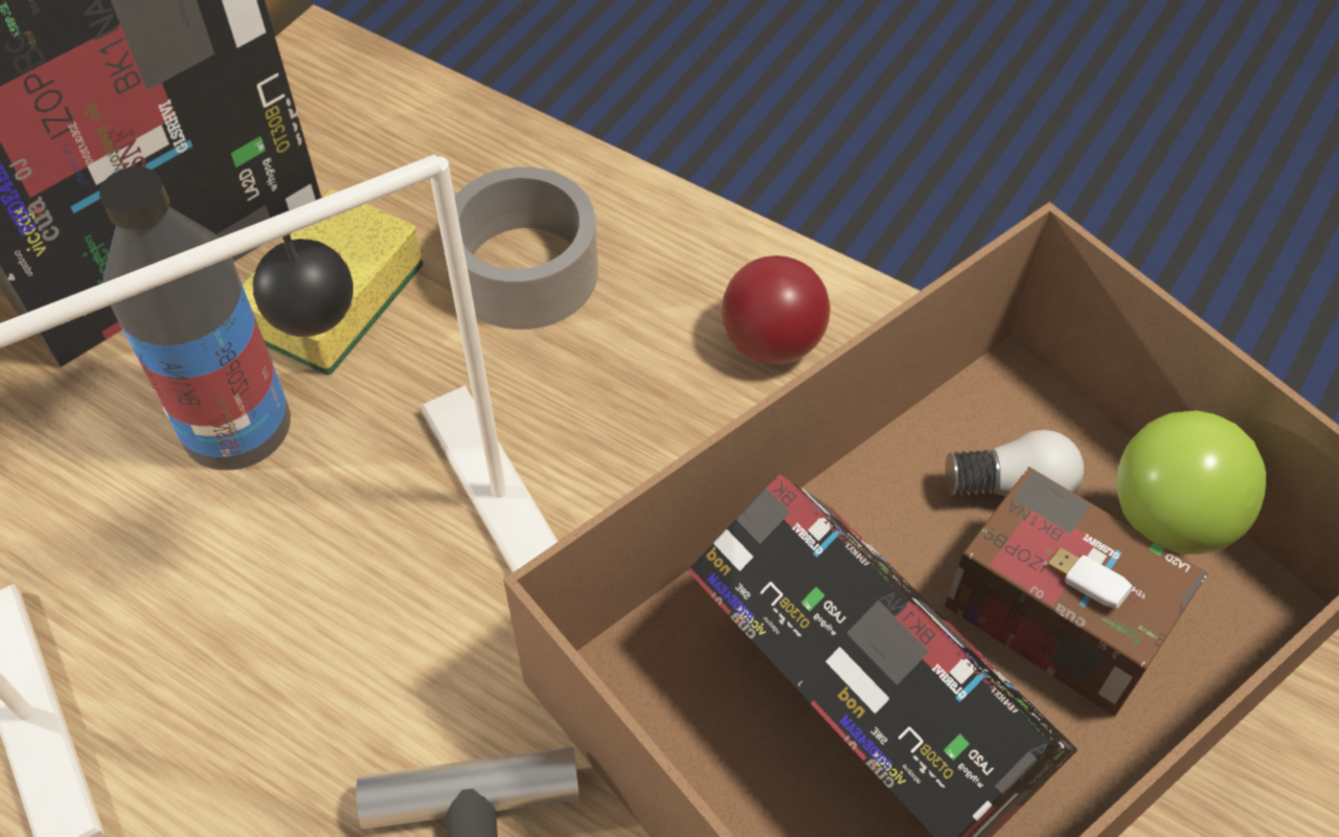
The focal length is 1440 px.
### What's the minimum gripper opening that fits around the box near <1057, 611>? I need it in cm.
10.6 cm

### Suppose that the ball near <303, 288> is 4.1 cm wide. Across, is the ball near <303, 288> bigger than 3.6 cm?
yep

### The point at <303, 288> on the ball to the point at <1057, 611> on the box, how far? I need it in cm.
40.1 cm

